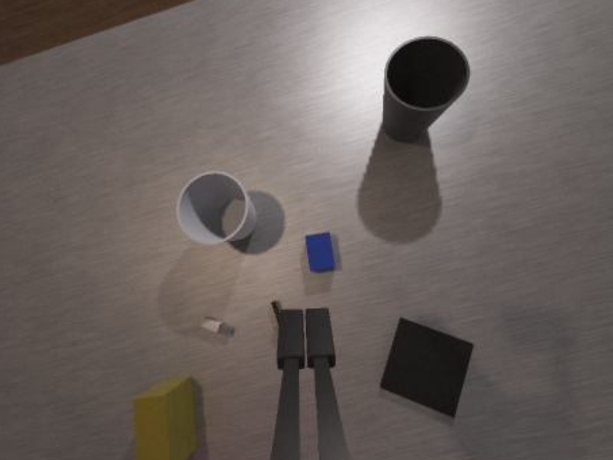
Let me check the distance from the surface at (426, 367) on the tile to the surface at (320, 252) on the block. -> around 185 mm
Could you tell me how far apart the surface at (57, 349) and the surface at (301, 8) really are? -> around 619 mm
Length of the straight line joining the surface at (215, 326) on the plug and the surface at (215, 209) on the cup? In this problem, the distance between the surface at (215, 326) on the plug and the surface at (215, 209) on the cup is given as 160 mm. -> 160 mm
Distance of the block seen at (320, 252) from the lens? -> around 393 mm
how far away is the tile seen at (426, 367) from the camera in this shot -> around 380 mm
